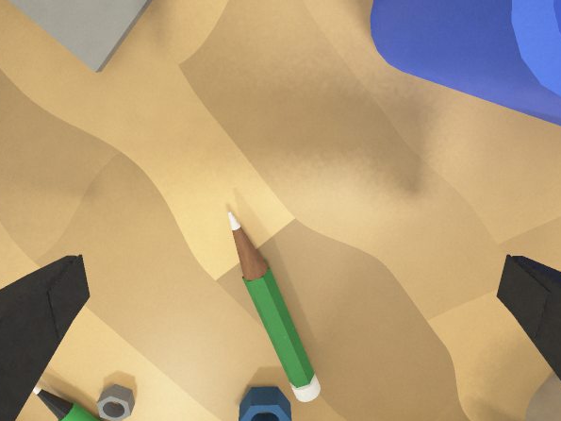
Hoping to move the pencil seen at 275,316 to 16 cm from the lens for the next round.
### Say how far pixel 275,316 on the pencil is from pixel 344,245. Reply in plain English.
Just about 3.6 cm.

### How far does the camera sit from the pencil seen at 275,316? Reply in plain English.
Depth: 15.1 cm.

